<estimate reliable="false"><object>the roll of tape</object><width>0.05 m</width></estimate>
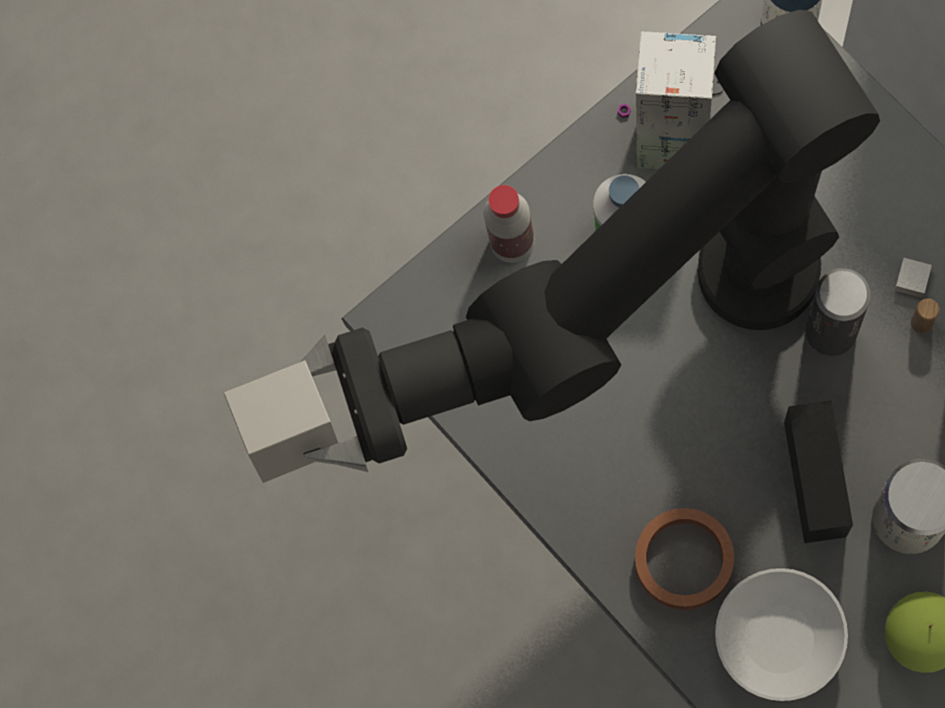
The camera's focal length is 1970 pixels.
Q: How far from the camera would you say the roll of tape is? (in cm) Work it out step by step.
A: Actual size ≈ 9.6 cm
Endpoints: (635, 559), (733, 559)
Size in the image = 733 - 635 = 98 px
Distance = focal length × actual size / size in the image = 1970 × 9.6 / 98 = 193.0 cm
